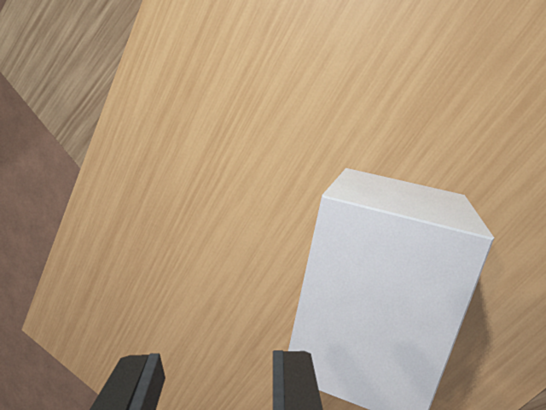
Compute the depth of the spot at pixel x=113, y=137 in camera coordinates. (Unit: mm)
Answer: 290
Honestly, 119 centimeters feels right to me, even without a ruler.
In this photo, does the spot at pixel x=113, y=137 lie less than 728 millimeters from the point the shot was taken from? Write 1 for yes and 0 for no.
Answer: 1
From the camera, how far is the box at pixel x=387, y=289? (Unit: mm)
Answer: 168
